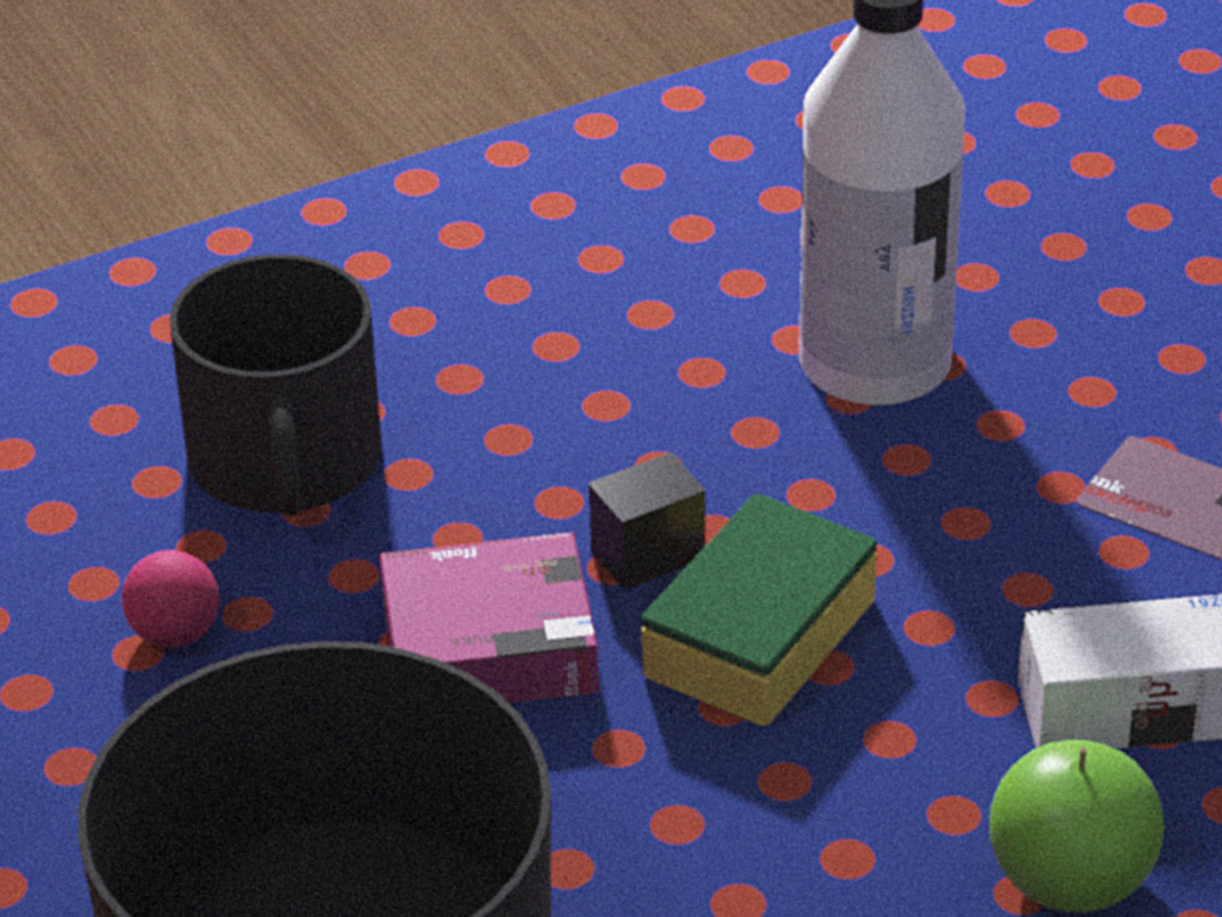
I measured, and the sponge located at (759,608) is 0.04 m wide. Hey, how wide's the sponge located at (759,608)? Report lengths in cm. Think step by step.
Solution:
Actual span ≈ 4.0 cm (from the question)
No estimate is needed, so the answer is 4.0 cm.
